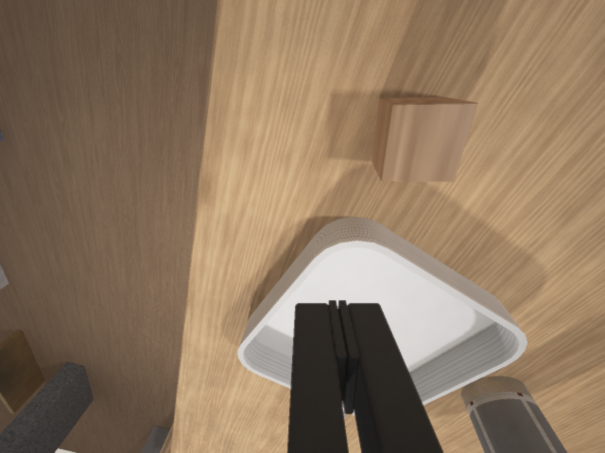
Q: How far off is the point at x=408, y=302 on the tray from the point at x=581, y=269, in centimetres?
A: 12.3 centimetres.
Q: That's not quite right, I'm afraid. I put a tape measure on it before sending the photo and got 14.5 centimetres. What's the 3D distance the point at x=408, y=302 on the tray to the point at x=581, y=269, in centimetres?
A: 14.5 centimetres.
